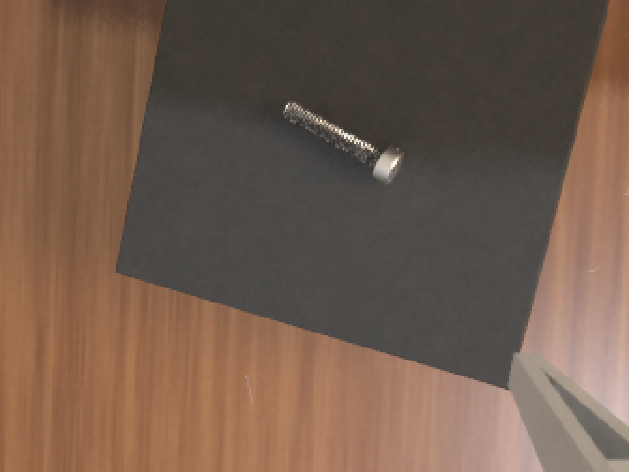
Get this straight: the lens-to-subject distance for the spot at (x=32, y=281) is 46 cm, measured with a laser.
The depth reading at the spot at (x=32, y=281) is 46 cm.
